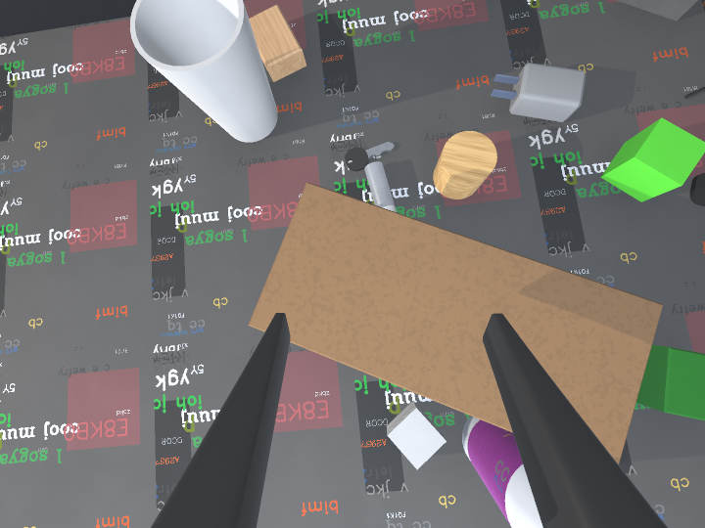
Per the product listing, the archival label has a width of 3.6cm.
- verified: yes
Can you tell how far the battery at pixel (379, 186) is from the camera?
25.2cm
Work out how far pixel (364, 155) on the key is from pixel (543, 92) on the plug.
13.6cm
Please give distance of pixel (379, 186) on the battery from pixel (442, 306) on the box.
11.9cm
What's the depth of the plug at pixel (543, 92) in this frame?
24.2cm
